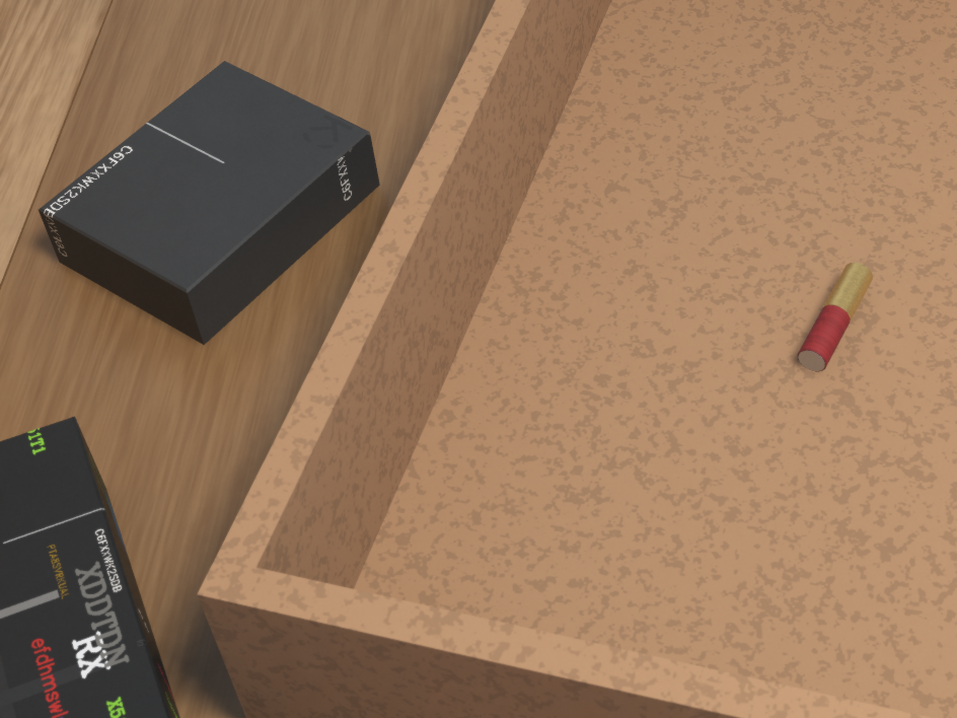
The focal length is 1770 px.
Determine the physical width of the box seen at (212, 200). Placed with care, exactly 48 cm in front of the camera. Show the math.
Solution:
Depth = 48.0 cm (as stated)
Opposite edges: (107, 289), (311, 104)
Span in pixels = sqrt((311 - 107)^2 + (289 - 104)^2) = 275 px
True span = depth * span in pixels / focal length = 48.0 * 275 / 1770 = 7.5 cm
